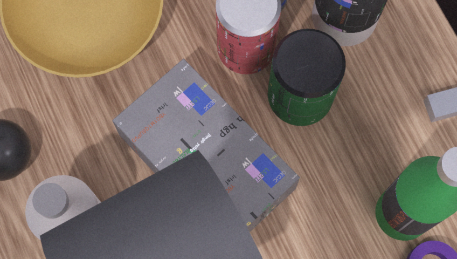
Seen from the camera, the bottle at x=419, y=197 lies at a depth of 74.3cm.
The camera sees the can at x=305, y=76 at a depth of 82.5cm.
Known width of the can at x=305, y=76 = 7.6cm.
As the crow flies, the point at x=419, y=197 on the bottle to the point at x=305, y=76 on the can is 18.4cm.
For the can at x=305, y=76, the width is 7.6cm.
